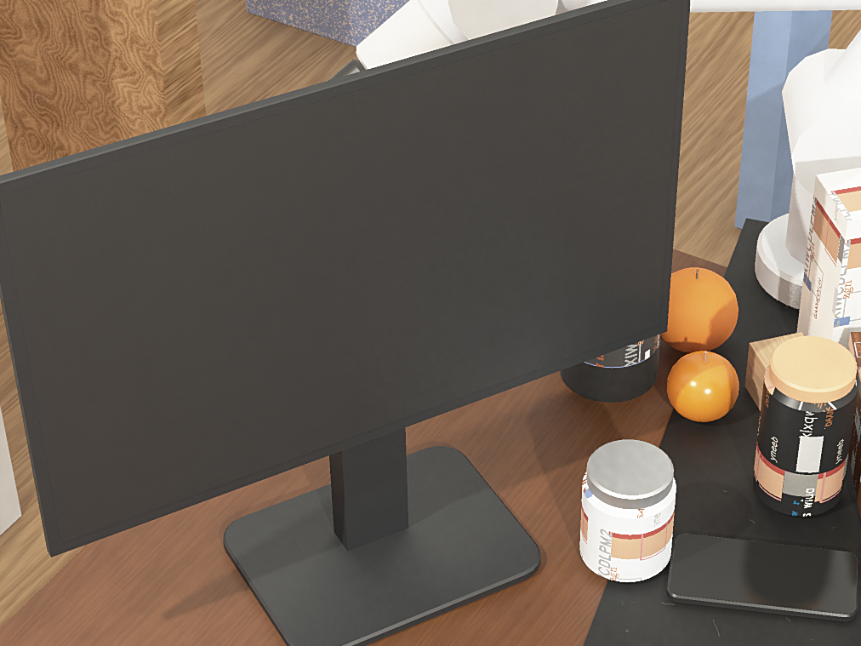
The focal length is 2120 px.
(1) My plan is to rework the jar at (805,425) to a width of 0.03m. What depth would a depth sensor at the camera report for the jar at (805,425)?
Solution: 1.68m
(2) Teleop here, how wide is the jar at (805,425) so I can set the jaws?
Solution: 0.07m
